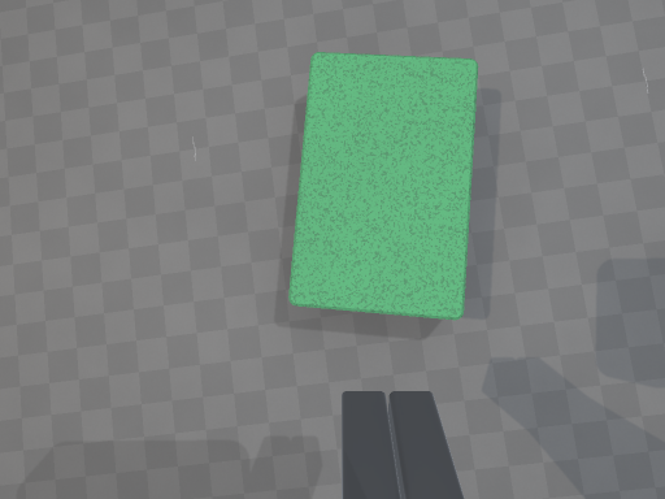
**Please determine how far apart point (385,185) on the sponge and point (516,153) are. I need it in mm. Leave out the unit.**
67

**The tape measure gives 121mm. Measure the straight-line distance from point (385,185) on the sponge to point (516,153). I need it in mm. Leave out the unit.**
121

